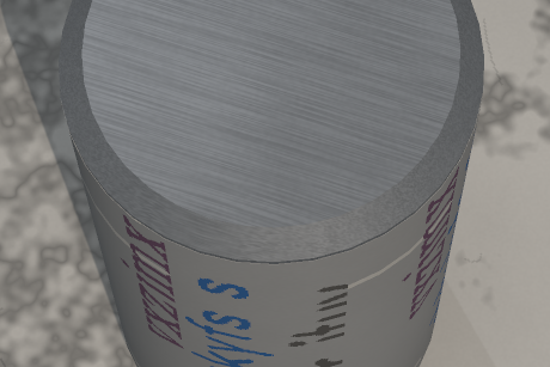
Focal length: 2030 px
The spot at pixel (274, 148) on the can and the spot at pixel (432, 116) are 24 mm apart.
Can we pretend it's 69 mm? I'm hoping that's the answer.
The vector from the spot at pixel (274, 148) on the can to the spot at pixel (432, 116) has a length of 24 mm.
